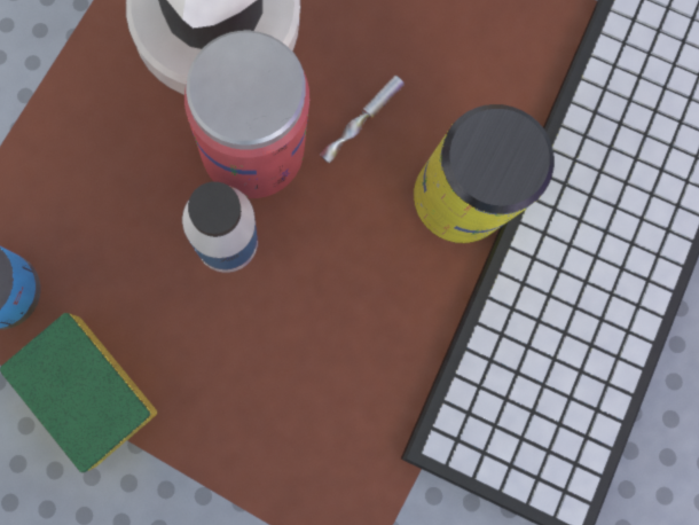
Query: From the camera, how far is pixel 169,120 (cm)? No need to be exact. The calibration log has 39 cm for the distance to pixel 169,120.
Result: The range from the camera to pixel 169,120 is 39 cm.
